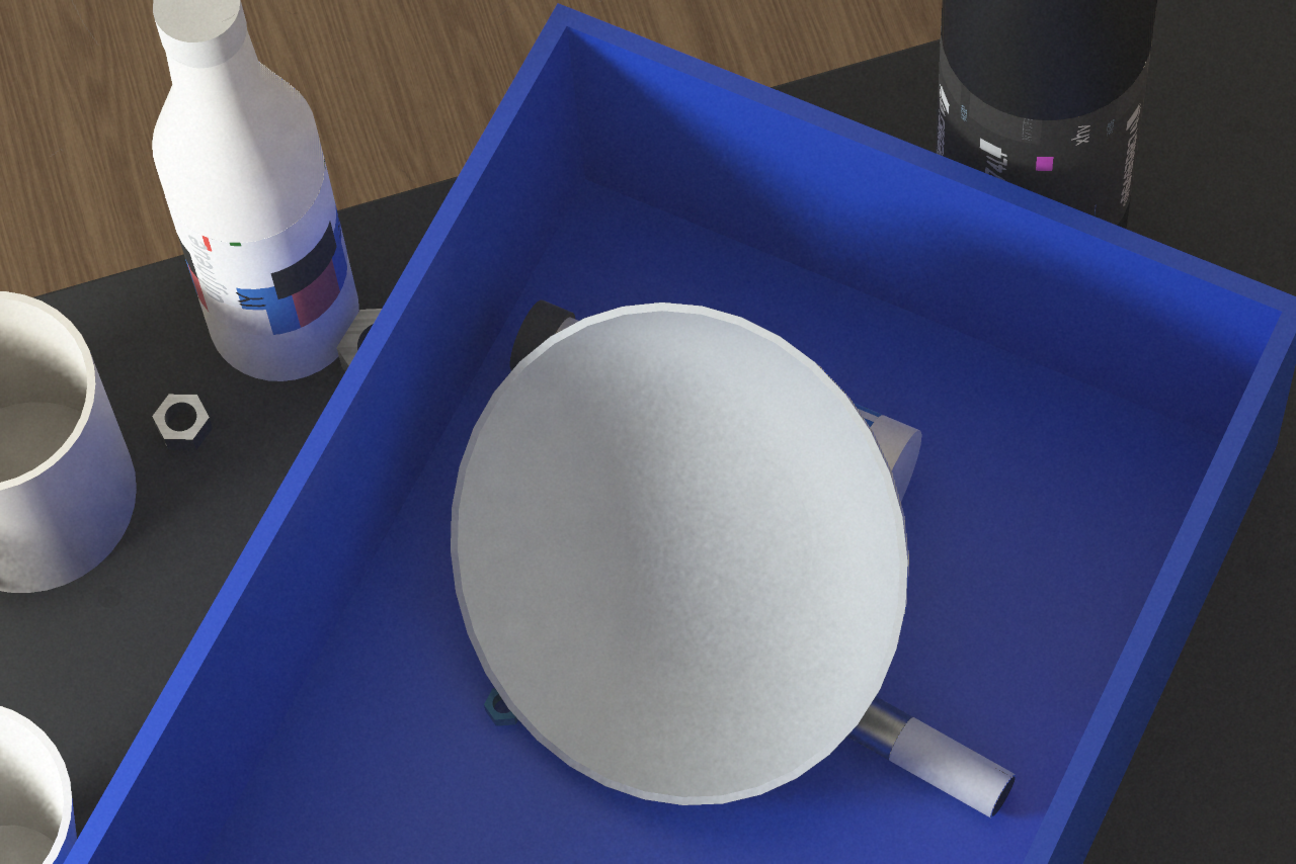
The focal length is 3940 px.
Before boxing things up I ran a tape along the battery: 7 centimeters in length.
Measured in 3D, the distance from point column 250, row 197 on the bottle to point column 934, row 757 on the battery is 37 centimeters.
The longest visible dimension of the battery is 7 centimeters.
